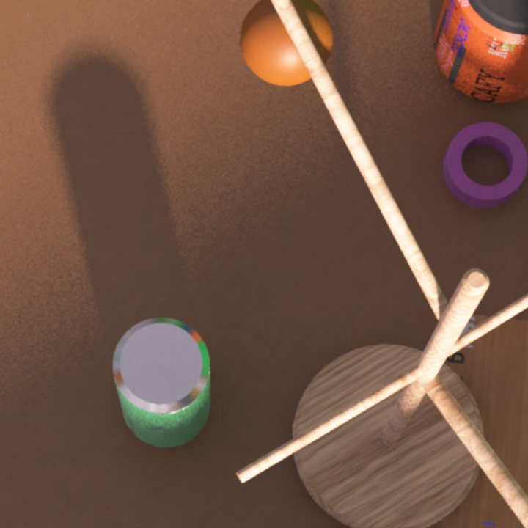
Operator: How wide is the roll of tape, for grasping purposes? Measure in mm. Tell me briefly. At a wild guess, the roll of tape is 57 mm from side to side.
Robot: Roughly 49 mm.
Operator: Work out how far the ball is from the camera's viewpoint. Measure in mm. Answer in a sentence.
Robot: I'd say 868 mm.
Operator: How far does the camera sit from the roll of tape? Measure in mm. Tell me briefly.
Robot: Close to 1246 mm.
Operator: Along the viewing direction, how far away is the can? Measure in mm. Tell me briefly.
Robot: 1090 mm.
